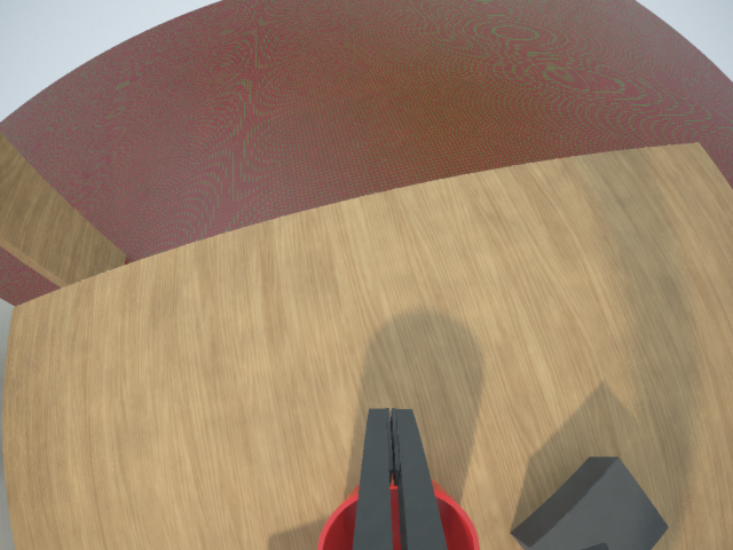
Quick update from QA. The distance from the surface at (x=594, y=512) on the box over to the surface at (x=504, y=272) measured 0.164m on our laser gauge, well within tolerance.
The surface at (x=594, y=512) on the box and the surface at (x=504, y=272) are 0.164m apart.
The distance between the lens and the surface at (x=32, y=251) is 0.633m.
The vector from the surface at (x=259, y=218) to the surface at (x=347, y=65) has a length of 0.902m.
